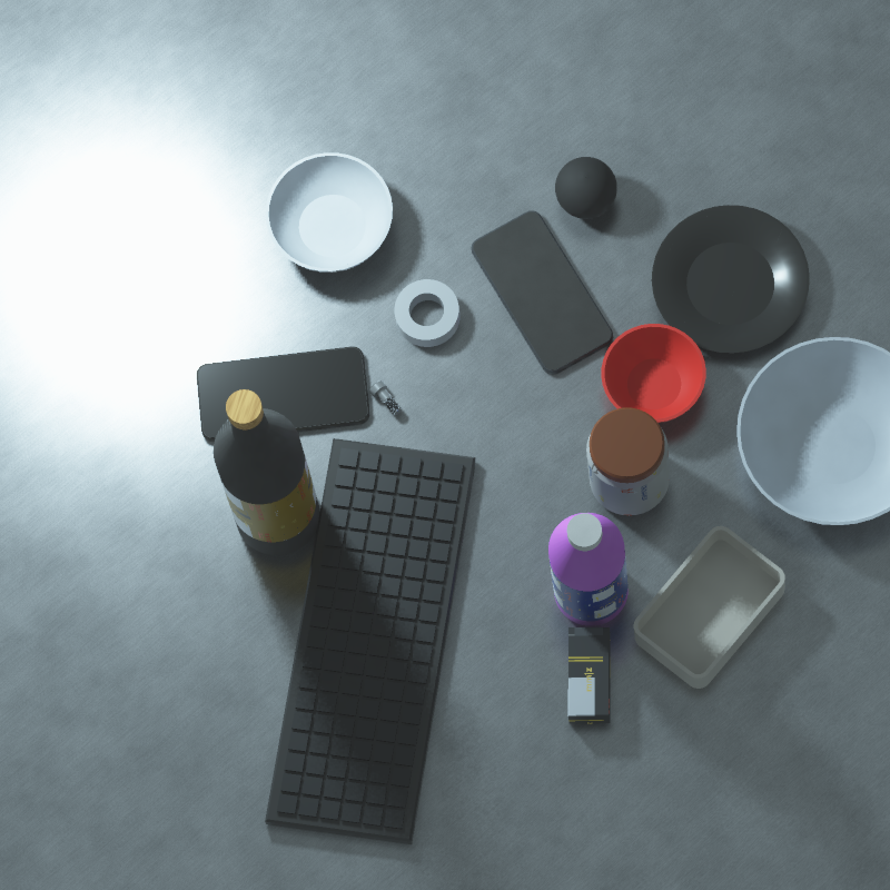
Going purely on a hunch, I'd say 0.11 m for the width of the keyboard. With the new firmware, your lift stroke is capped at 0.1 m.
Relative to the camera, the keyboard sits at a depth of 4.2 m.
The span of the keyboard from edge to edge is 0.13 m.
